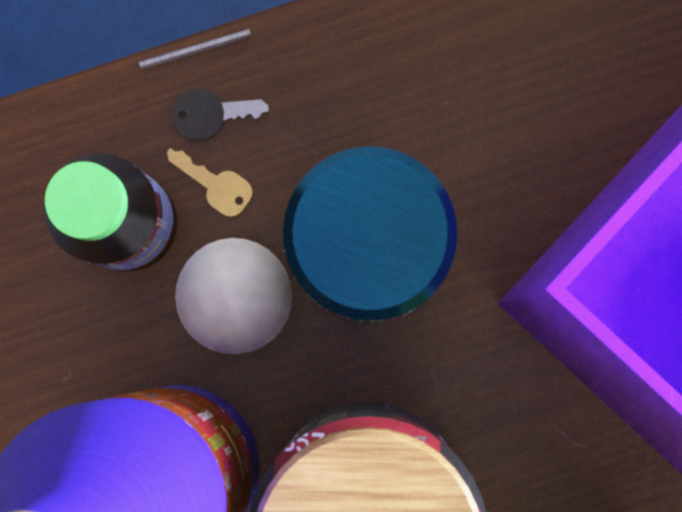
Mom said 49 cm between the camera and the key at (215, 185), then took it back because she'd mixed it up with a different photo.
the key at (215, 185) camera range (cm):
63.2
